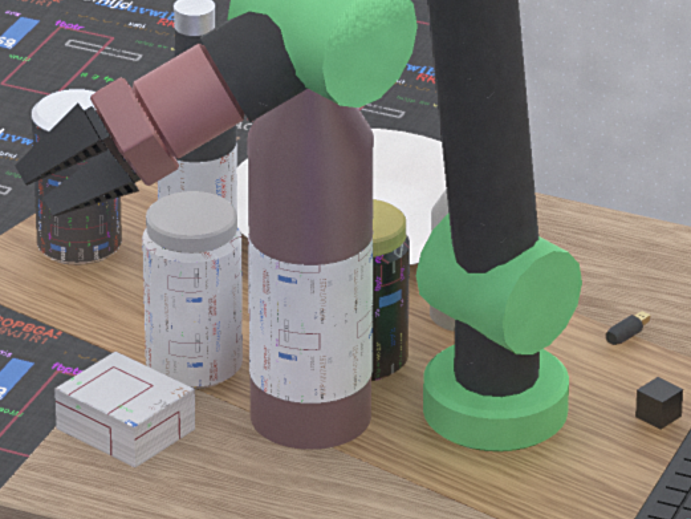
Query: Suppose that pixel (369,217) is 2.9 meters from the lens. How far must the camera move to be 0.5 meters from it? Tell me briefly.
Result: That would be 2.4 meters.
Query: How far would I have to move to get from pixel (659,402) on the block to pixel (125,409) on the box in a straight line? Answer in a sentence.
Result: Measured point to point, pixel (659,402) on the block and pixel (125,409) on the box are 0.38 meters apart.
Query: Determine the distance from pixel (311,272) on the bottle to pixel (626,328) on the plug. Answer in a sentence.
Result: The segment joining pixel (311,272) on the bottle and pixel (626,328) on the plug has a length of 0.31 meters.
